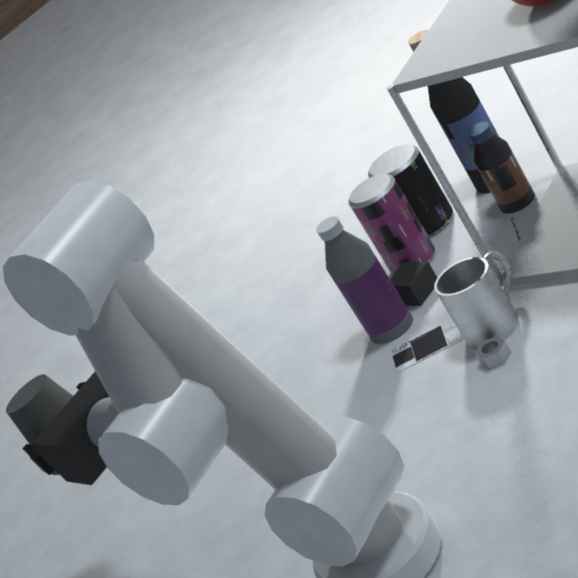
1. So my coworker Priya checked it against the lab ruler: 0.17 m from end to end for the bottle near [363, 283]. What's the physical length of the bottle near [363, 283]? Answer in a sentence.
The span of the bottle near [363, 283] along its longest direction is 0.17 m.
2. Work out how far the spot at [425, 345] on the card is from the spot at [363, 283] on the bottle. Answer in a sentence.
As the crow flies, the spot at [425, 345] on the card to the spot at [363, 283] on the bottle is 0.1 m.
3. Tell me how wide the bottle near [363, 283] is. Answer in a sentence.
For the bottle near [363, 283], the width is 0.06 m.
